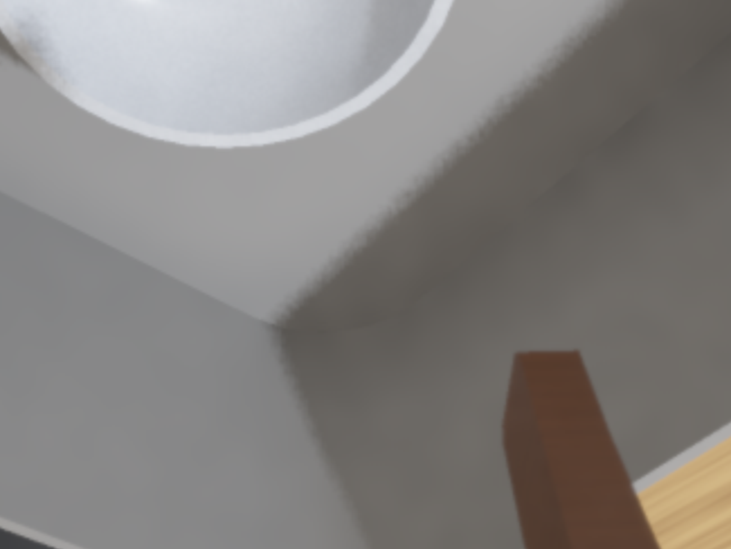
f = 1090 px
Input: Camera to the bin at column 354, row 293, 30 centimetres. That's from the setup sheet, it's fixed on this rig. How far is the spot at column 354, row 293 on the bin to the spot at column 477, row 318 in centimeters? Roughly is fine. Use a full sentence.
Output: Between the spot at column 354, row 293 on the bin and the spot at column 477, row 318, the distance is 4 centimetres.
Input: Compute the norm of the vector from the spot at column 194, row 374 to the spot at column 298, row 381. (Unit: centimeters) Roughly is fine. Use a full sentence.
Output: The 3D distance between the spot at column 194, row 374 and the spot at column 298, row 381 comes to 3 centimetres.
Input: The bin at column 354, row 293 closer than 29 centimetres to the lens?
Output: Nope.
